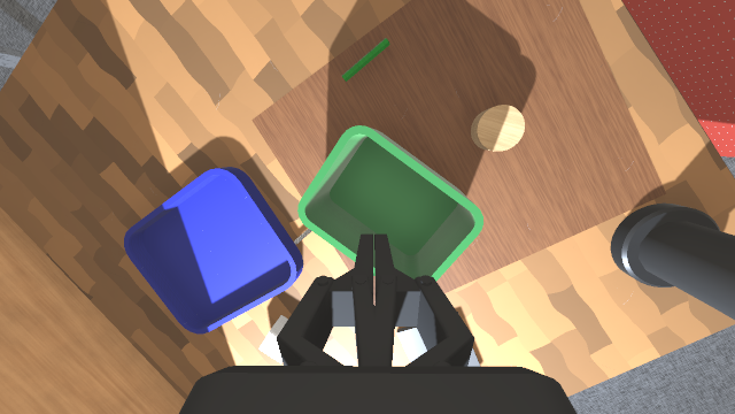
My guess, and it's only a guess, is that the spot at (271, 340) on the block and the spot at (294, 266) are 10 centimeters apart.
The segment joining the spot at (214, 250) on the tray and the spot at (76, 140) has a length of 24 centimeters.
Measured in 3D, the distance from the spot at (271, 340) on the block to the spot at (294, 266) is 11 centimeters.
